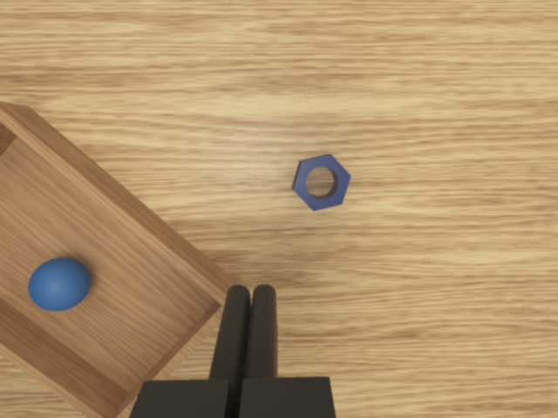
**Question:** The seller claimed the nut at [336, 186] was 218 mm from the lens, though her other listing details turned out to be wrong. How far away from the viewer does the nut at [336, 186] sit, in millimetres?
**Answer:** 253

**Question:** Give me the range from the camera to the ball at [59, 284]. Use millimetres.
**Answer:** 235

